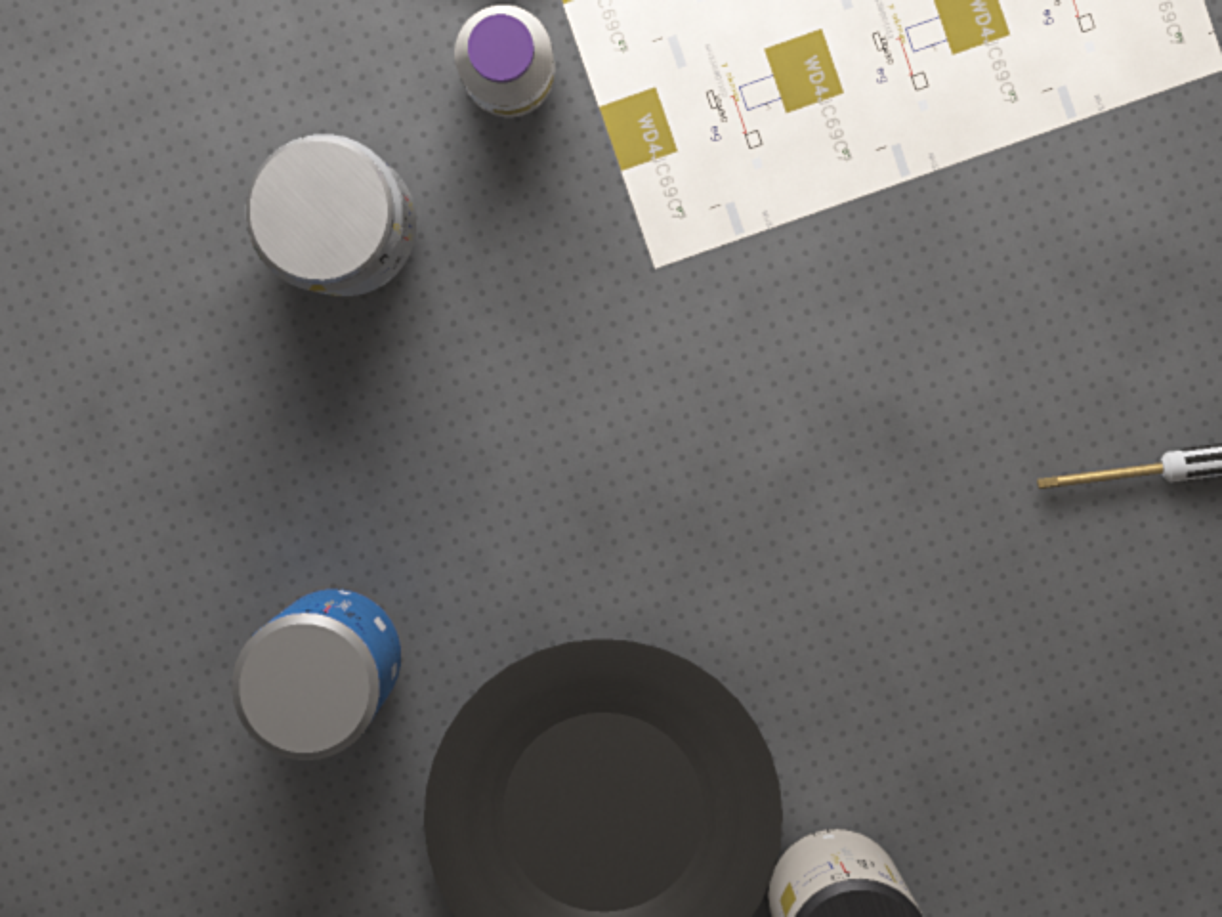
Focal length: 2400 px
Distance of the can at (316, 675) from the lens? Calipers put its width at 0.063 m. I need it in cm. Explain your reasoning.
Actual size ≈ 6.3 cm, as given
Endpoints: (267, 623), (367, 723)
Size in the image = sqrt((367 - 267)^2 + (723 - 623)^2) = 141 px
Distance = focal length * actual size / size in the image = 2400 * 6.3 / 141 = 107.2 cm
